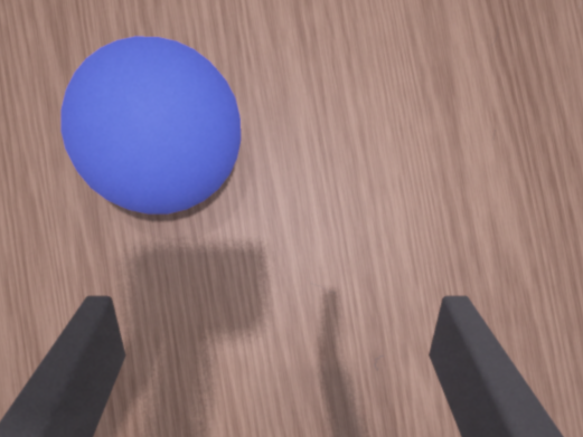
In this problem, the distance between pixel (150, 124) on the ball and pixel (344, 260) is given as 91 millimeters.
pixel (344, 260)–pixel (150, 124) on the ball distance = 91 millimeters
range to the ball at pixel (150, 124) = 118 millimeters
